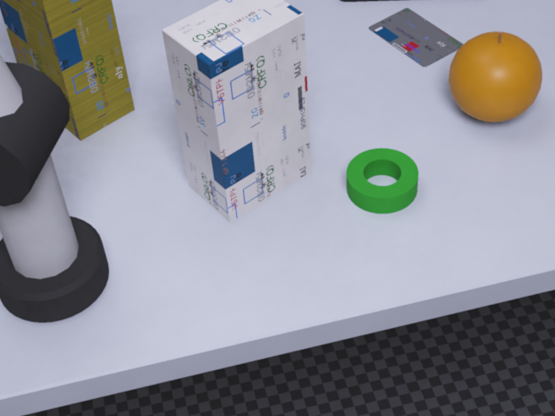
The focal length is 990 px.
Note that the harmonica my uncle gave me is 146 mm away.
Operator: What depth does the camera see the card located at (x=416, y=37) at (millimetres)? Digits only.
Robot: 994
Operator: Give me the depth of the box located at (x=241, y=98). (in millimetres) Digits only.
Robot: 756
